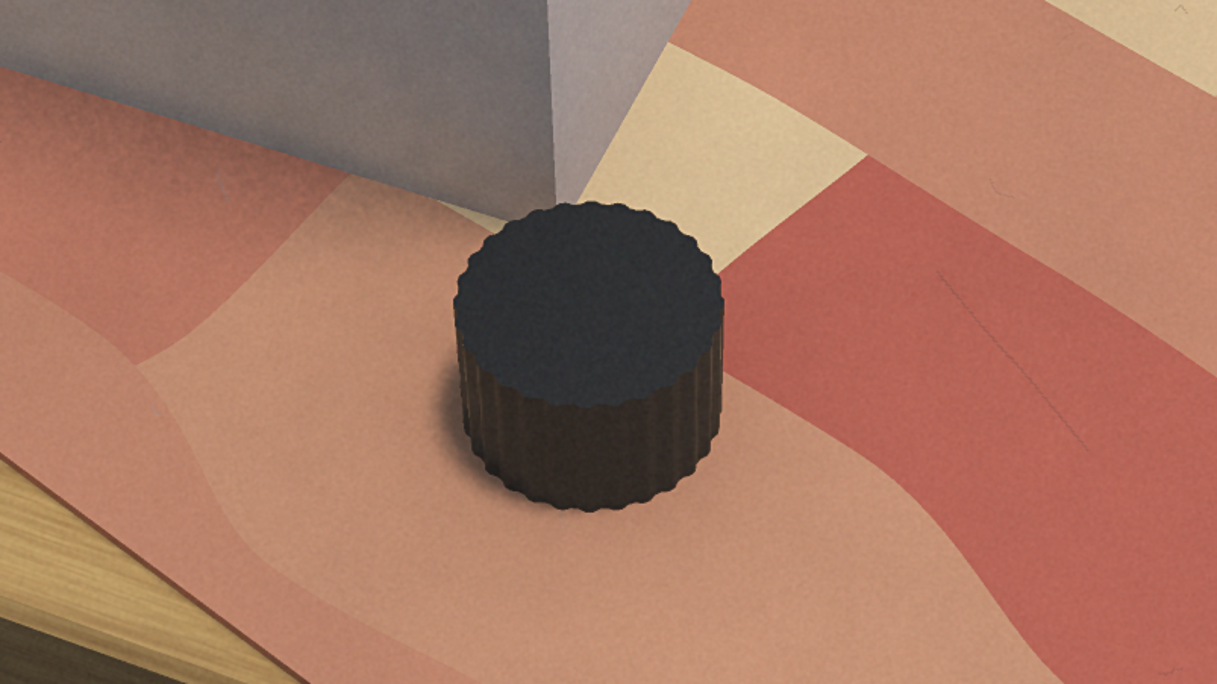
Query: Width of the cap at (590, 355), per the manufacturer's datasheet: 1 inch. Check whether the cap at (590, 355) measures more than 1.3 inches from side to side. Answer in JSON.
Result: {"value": false}
